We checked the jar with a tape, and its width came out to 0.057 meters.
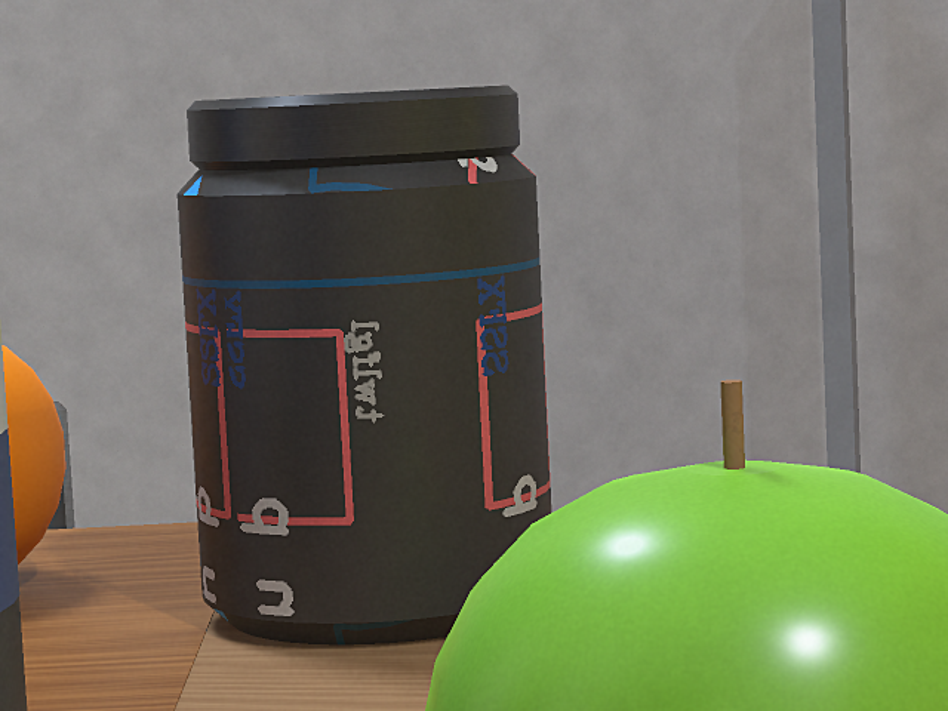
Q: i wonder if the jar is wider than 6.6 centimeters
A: nope
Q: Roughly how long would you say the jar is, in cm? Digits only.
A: 8.5
